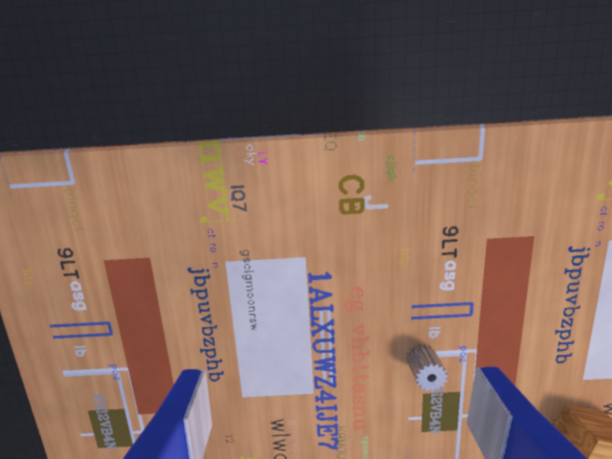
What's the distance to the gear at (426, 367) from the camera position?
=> The depth is 233 millimeters.
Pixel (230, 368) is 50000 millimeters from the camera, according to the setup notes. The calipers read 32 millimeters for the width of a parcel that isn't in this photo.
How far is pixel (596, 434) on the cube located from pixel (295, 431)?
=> approx 203 millimeters
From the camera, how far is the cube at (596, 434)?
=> Roughly 244 millimeters from the viewpoint.
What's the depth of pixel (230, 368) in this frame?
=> Roughly 257 millimeters. The 50000 millimeters figure must have the wrong number or unit.
